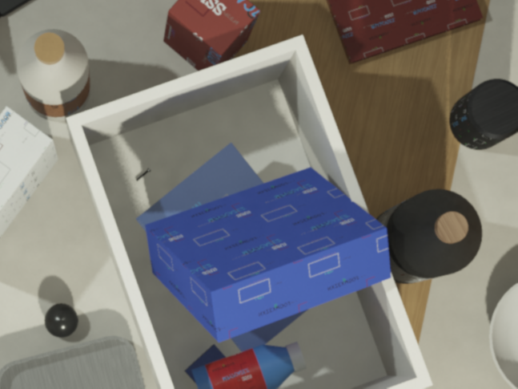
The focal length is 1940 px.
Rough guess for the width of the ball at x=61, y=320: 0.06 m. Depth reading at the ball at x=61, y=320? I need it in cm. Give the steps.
True size ≈ 3.7 cm
Opposite edges: (44, 320), (78, 320)
Apparent size = 78 - 44 = 34 px
Distance from the camera = focal length · true size / apparent size = 1940 · 3.7 / 34 = 211.1 cm
